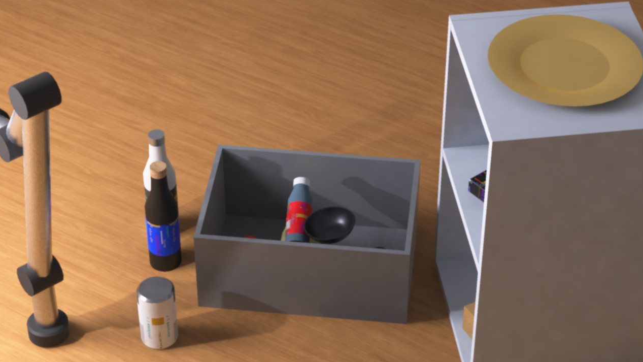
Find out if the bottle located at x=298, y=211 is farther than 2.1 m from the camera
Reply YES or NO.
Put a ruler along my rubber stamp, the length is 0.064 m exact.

YES

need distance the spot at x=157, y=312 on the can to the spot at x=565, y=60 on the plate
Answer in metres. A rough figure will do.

It's about 0.8 m.

